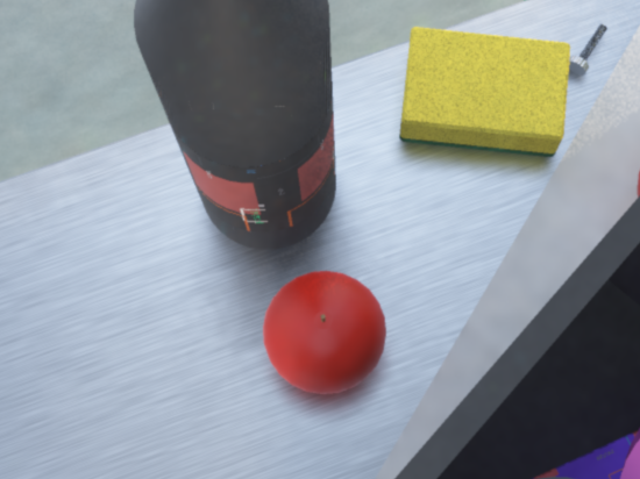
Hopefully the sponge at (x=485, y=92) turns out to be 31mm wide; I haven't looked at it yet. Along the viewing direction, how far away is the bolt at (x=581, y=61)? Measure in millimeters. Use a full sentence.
The depth at the bolt at (x=581, y=61) is 746 millimetres.
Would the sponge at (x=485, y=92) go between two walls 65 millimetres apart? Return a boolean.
False
